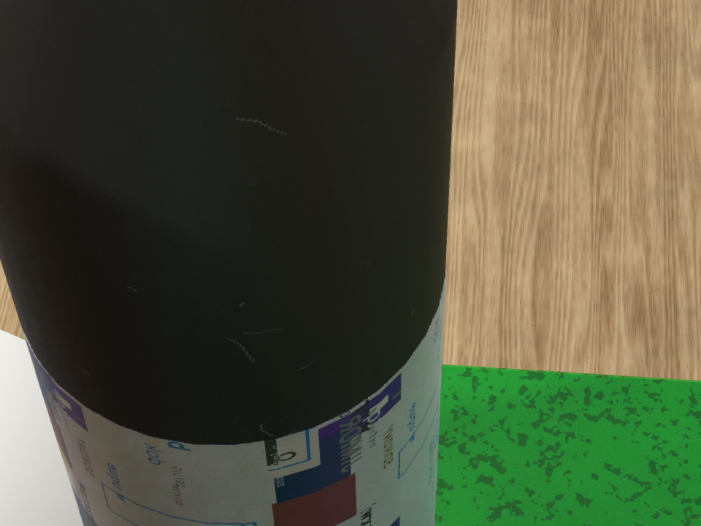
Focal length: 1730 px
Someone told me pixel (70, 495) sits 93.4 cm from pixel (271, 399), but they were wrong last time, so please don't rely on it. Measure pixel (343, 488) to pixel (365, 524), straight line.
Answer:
2.3 cm.
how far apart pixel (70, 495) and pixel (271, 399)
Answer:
19.6 cm.
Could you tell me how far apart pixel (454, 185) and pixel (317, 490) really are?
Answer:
119.2 cm.
